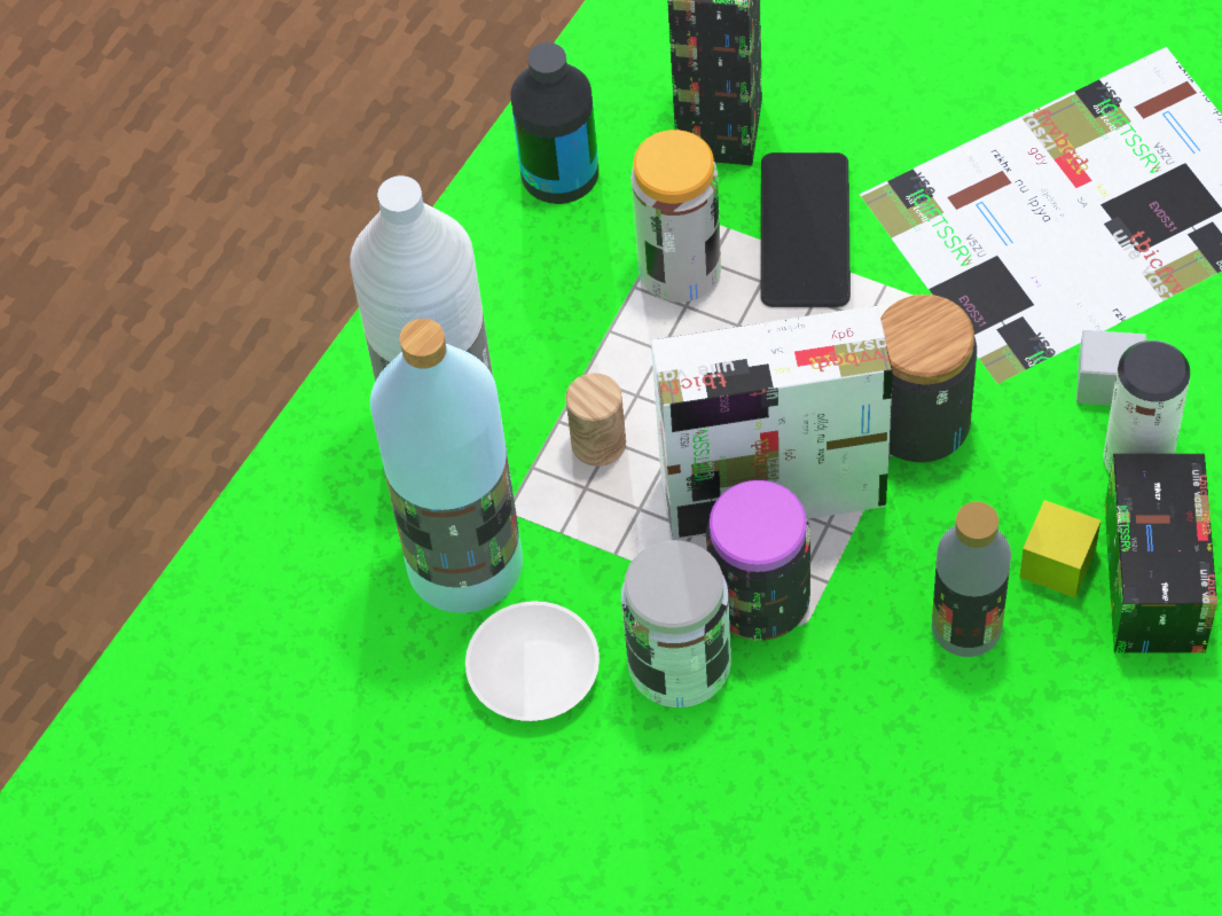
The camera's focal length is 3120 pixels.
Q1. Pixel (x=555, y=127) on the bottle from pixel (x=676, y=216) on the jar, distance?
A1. 0.14 m.

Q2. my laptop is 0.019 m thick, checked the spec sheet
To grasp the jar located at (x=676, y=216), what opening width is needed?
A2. 0.06 m.

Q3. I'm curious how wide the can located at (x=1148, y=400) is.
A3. 0.05 m.

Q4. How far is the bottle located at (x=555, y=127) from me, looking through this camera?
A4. 2.44 m.

